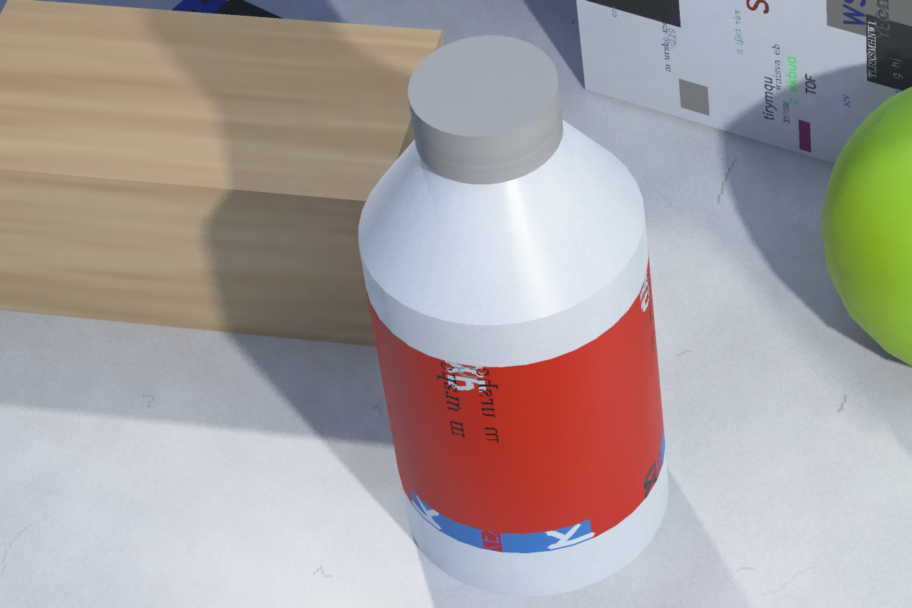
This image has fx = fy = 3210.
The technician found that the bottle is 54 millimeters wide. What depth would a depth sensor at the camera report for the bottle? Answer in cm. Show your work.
Real size = 5.4 cm (as stated)
Endpoints: (373, 329), (652, 301)
Apparent size = √((652 − 373)² + (329 − 301)²) = 280 px
Distance from the camera = focal length × real size / apparent size = 3210 × 5.4 / 280 = 61.9 cm
